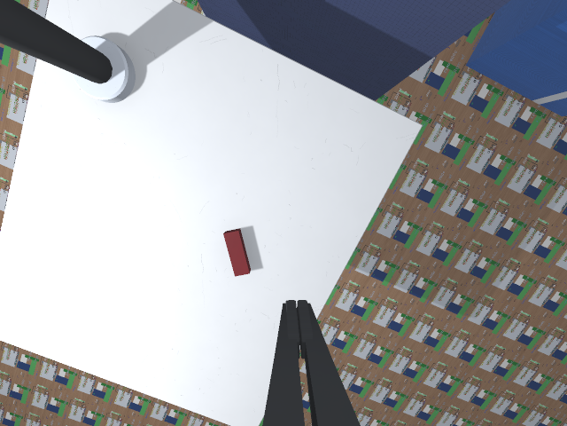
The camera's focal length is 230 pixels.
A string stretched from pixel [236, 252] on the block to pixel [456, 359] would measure 74 inches.
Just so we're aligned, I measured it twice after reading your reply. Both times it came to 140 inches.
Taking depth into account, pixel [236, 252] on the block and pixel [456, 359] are 140 inches apart.
